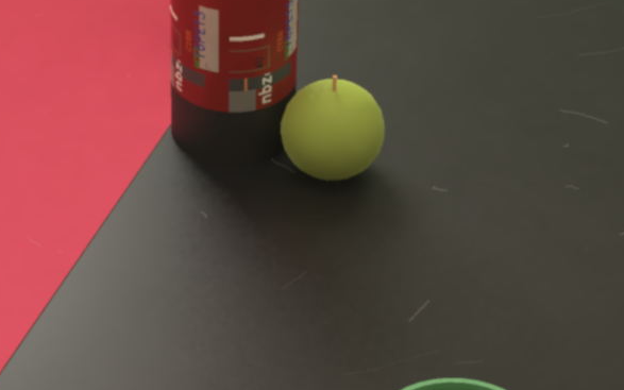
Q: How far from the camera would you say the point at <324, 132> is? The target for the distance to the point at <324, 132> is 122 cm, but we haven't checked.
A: 166 cm
